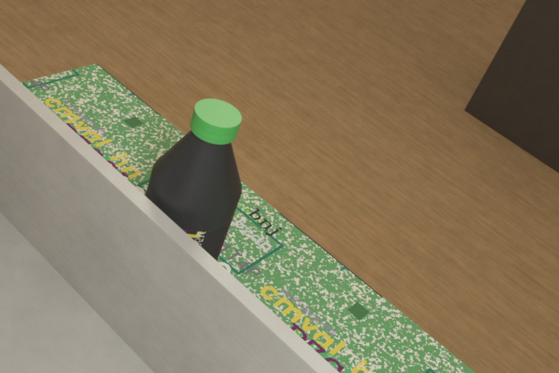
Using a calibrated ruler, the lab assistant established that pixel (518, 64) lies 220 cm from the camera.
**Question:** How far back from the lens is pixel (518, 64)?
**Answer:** 220 cm

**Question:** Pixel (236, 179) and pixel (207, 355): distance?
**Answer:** 9.3 cm

